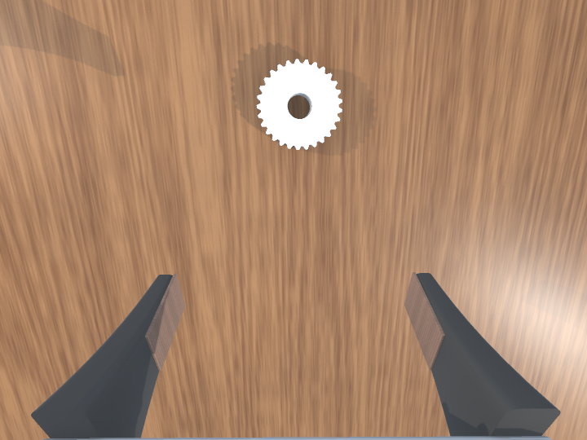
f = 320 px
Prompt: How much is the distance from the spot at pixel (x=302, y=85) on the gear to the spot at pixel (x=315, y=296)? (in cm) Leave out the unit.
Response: 14

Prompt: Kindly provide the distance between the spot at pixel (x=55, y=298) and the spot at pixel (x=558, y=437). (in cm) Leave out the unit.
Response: 42.2

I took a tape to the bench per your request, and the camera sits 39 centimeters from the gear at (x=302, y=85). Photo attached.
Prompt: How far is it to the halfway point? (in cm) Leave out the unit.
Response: 19.5

